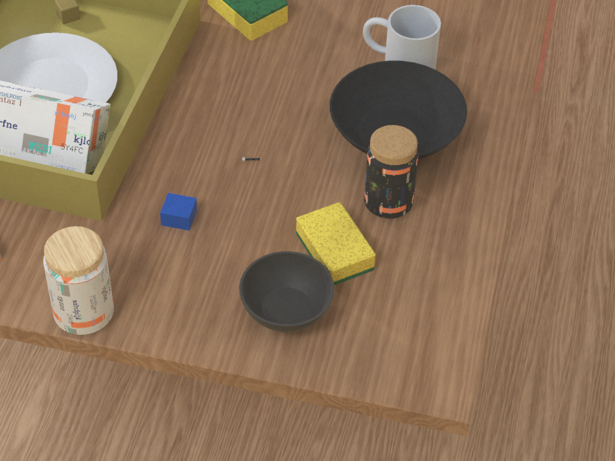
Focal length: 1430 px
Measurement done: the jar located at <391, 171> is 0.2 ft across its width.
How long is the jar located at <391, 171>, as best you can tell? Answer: 0.4 ft
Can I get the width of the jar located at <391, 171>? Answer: 0.2 ft
